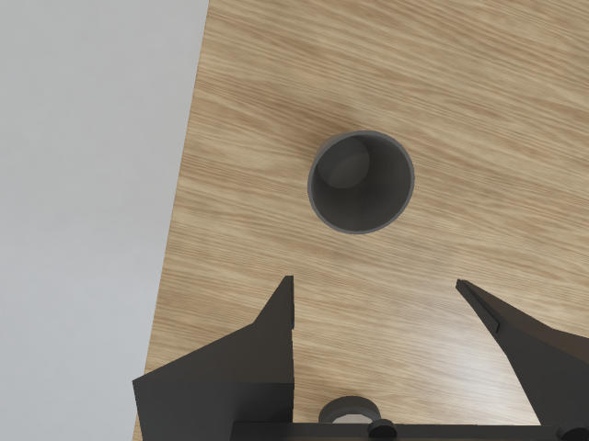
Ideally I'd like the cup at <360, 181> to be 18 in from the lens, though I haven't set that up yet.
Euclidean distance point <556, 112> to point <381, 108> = 7 in
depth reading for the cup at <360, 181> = 14 in
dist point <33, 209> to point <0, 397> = 40 in
